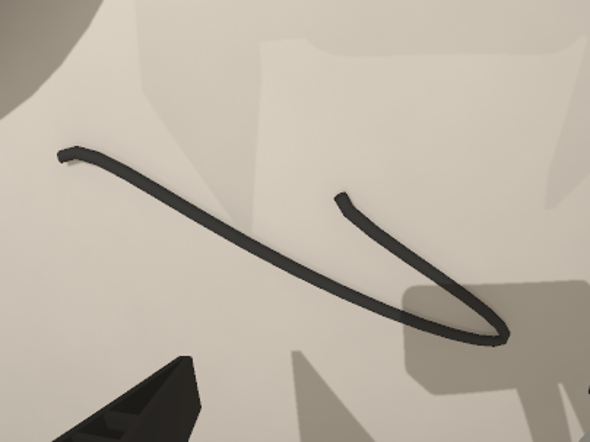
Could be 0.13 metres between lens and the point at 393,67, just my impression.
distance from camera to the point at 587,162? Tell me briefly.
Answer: The point at 587,162 is at a depth of 0.144 metres.
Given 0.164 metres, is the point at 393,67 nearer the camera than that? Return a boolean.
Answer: true
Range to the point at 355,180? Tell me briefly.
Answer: The camera sees the point at 355,180 at a depth of 0.15 metres.
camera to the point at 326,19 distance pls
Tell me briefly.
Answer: Seen from the camera, the point at 326,19 lies at a depth of 0.131 metres.
